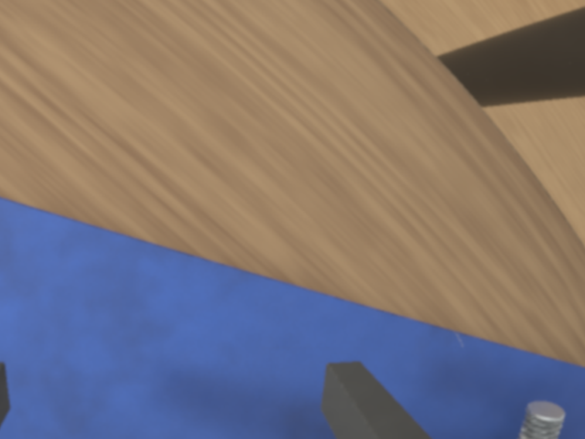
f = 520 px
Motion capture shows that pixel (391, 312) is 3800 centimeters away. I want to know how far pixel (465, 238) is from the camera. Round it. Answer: 16 centimeters
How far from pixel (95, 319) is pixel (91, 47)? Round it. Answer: 7 centimeters
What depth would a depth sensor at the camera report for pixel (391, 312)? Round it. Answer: 3800 centimeters can't be right. It looks like about 15 centimeters.
